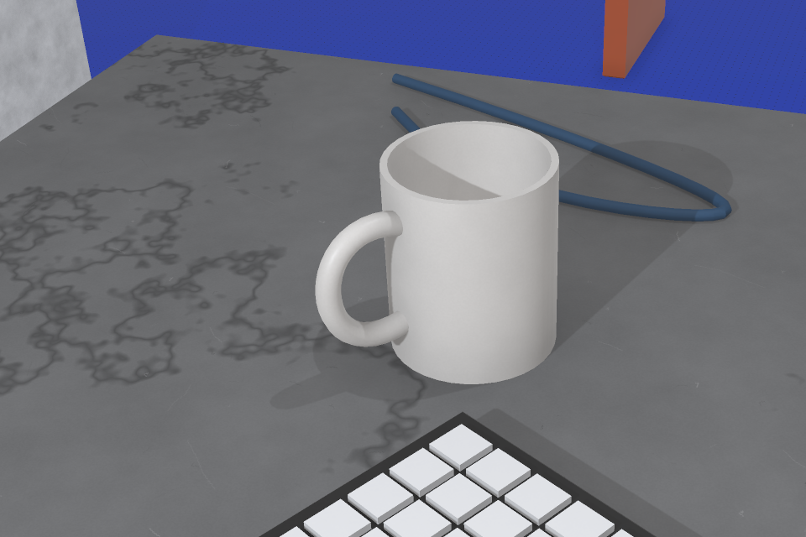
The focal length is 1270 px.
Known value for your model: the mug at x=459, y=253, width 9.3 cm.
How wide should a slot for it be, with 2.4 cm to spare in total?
11.7 cm
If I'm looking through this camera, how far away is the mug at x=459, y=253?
48.3 cm
